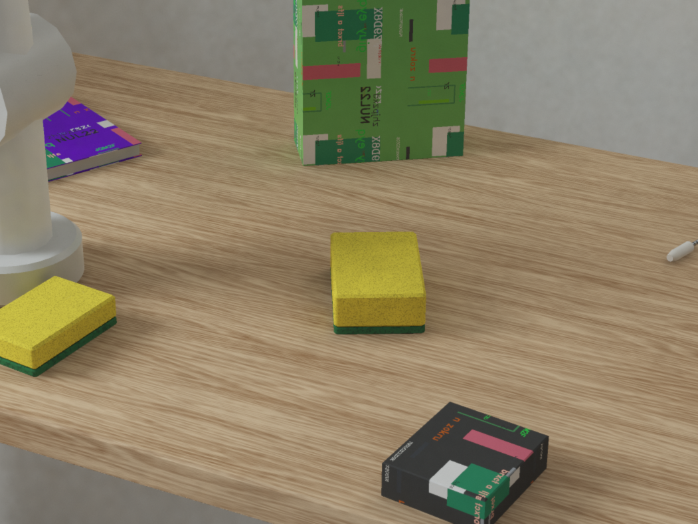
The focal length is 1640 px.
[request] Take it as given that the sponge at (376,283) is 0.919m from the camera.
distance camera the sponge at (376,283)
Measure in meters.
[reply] 0.919m
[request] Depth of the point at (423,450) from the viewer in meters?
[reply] 0.784m
